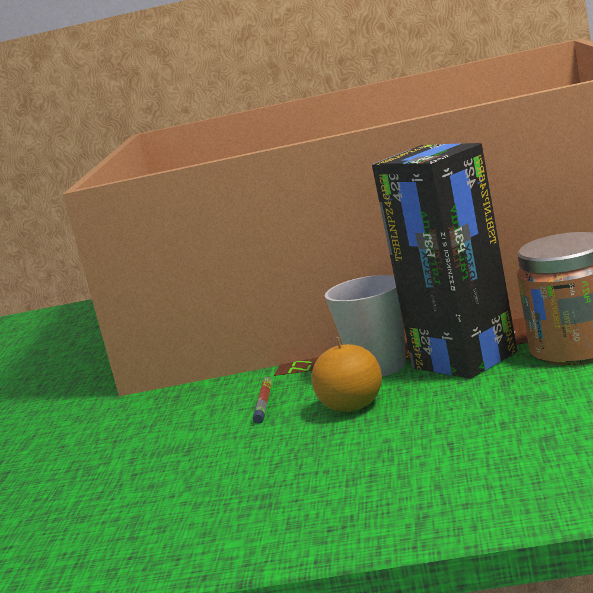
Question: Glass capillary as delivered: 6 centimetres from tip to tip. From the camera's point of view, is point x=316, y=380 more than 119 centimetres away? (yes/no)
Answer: no

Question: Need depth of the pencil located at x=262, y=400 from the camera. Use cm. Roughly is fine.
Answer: 104 centimetres

